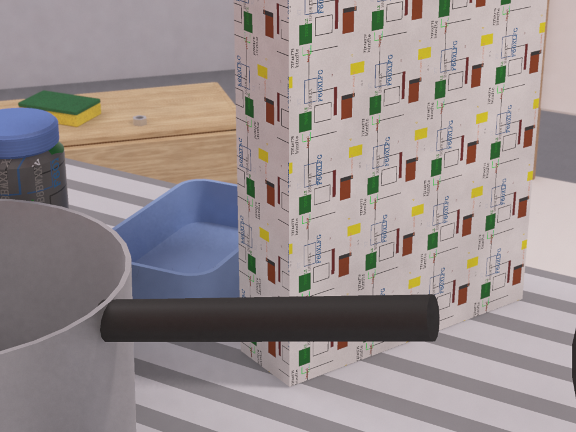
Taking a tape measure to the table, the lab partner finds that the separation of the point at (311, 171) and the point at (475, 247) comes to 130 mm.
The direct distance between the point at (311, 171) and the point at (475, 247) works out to 130 mm.
